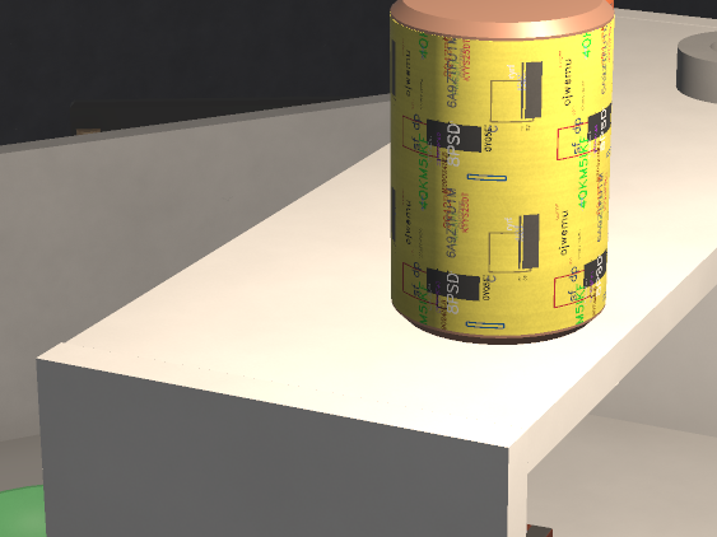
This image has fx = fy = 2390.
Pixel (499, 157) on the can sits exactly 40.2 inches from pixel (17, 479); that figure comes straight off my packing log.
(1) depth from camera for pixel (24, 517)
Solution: About 61.3 inches.
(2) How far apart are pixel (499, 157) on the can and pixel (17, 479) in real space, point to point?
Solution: 40.2 inches.
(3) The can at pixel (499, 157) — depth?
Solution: About 28.7 inches.
